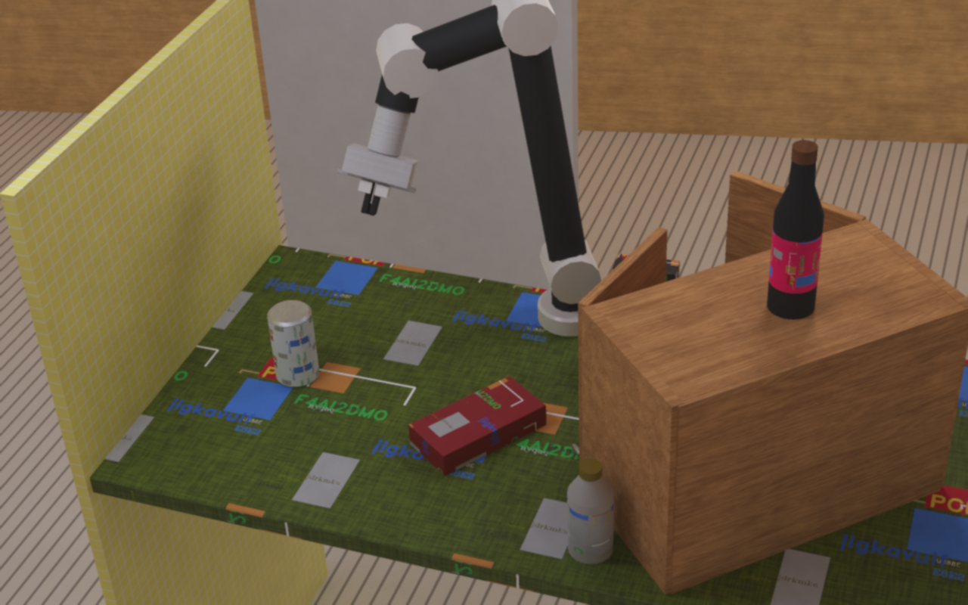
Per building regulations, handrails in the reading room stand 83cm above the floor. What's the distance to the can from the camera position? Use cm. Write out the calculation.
True span ≈ 13.4 cm
Edges: (287, 300), (298, 386)
Span in the image = √((298 − 287)² + (386 − 300)²) = 87 px
Focal length ≈ 1560 px
Depth = focal length × true span ÷ span in the image = 1560 × 13.4 ÷ 87 = 240.3 cm
